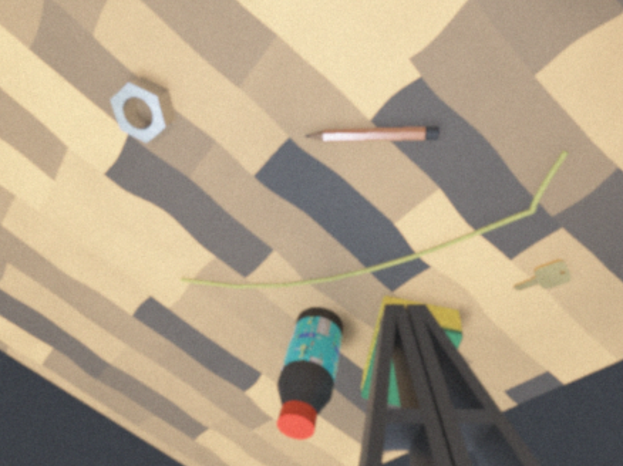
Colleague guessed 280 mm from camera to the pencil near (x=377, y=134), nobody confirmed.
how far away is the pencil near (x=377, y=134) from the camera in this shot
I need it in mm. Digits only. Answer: 316
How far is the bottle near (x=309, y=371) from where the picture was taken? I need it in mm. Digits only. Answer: 343
